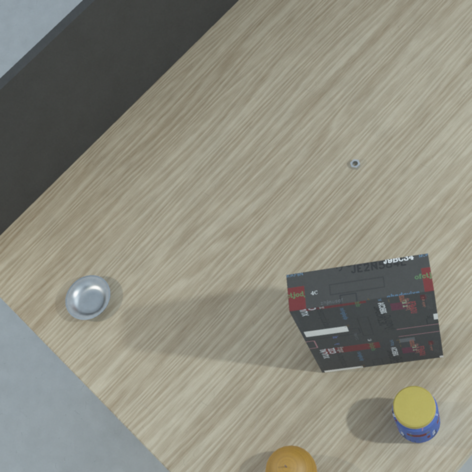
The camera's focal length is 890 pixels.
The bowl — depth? ~162 cm
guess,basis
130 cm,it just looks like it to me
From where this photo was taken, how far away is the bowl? ~162 cm
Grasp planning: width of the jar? ~6 cm
